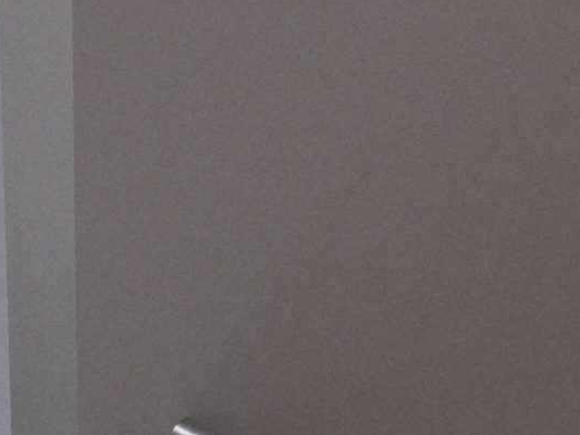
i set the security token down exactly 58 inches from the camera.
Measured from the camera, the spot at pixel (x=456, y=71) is 28 inches away.
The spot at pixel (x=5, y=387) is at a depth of 30 inches.
